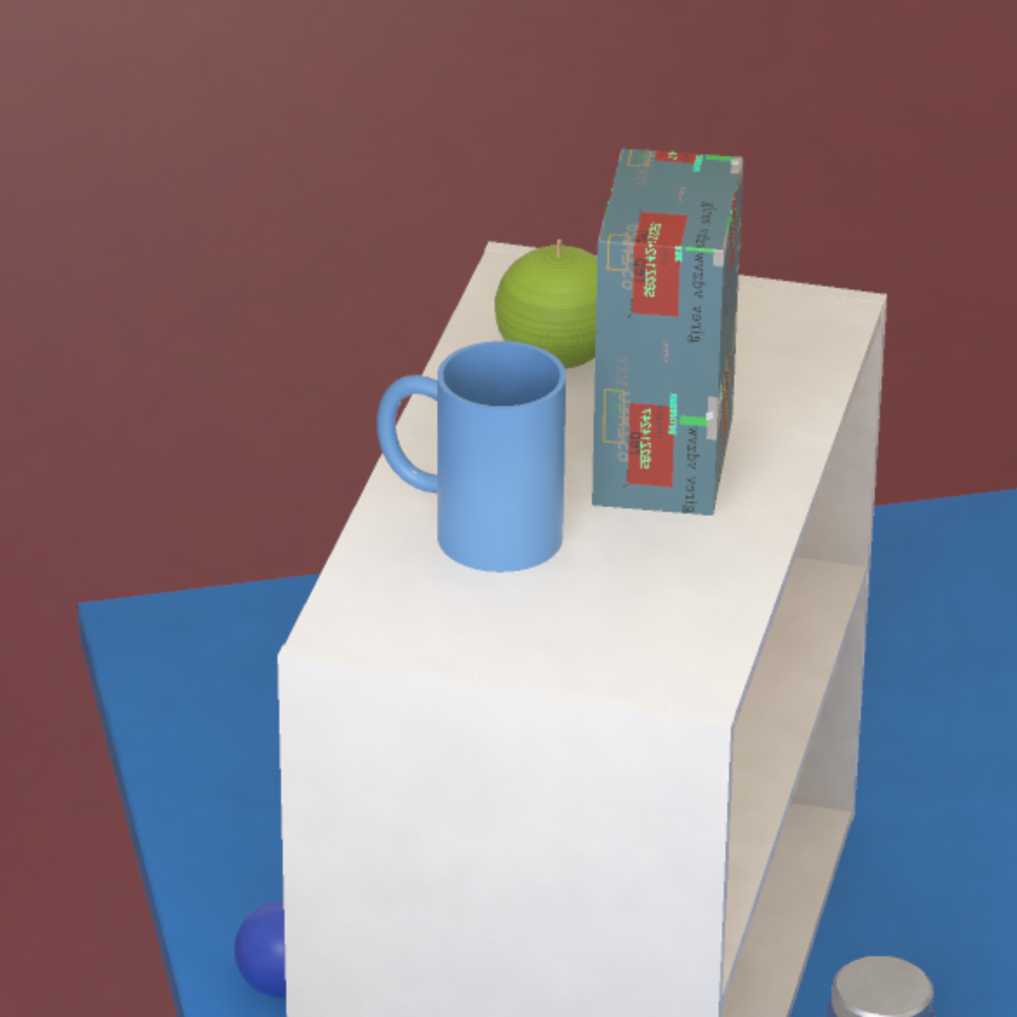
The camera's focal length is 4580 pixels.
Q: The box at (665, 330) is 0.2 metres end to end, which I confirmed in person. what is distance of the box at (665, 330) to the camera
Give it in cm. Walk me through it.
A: Actual size ≈ 20.0 cm (as stated)
Edges: (657, 509), (672, 153)
Apparent size = √((672 - 657)² + (509 - 153)²) = 356 px
Depth = focal length · actual size / apparent size = 4580 · 20.0 / 356 = 257.3 cm
